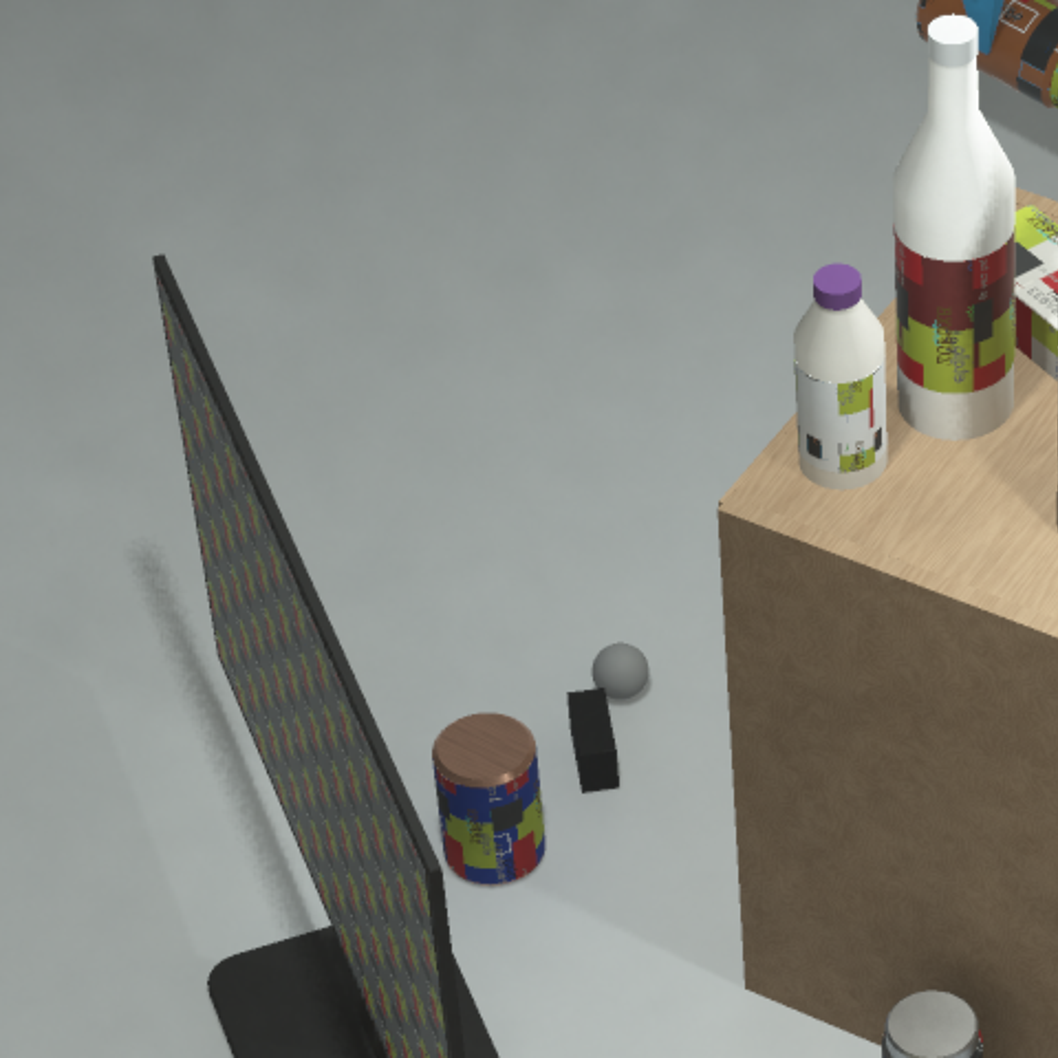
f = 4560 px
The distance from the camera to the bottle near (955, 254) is 2.8 metres.
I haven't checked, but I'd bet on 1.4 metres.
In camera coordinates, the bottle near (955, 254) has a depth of 2.8 metres.
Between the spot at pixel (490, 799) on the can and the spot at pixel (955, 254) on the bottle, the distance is 0.6 metres.
